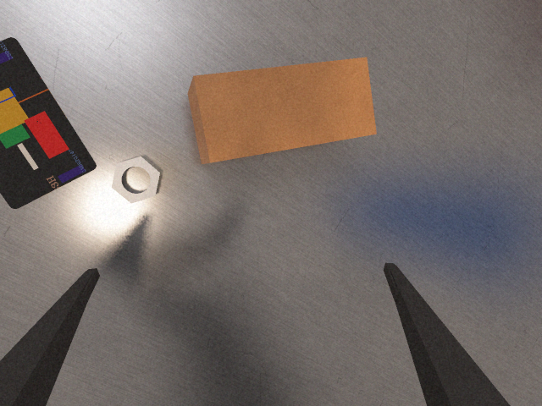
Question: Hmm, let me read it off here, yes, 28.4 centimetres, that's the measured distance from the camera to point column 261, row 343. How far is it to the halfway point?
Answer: 14.2 centimetres

